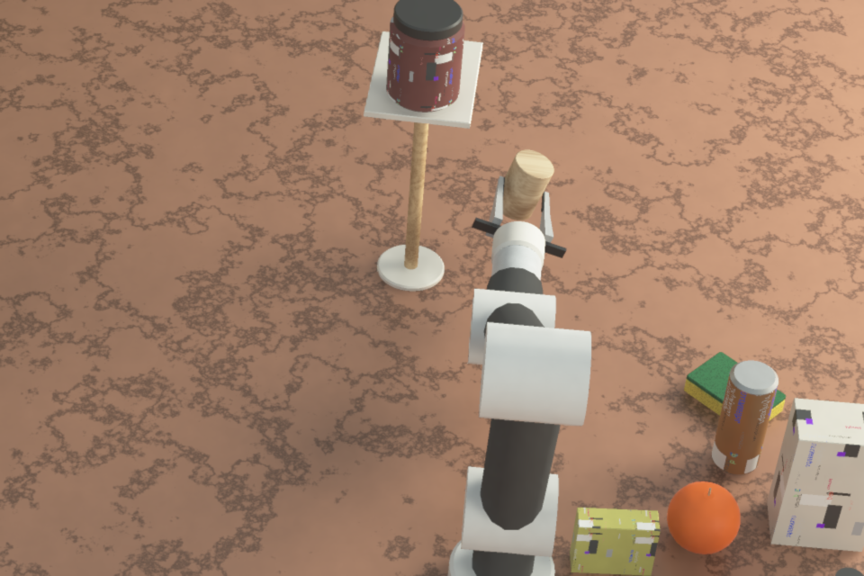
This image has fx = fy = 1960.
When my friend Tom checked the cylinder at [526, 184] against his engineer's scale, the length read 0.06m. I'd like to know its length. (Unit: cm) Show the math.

Actual size = 6.0 cm (given)
So the length is 6.0 cm.
